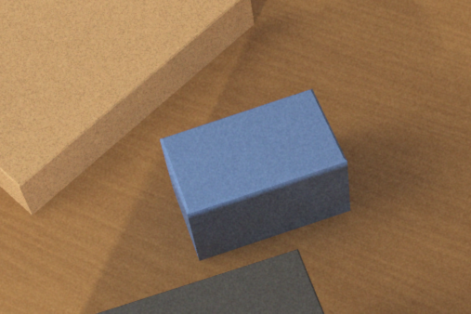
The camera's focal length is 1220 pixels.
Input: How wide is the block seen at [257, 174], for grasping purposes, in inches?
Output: Approximately 3.3 inches.
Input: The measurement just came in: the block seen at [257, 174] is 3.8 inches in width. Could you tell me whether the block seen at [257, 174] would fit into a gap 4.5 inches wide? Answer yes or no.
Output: Yes.
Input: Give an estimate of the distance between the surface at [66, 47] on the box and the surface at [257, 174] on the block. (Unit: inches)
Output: Approximately 6.9 inches.
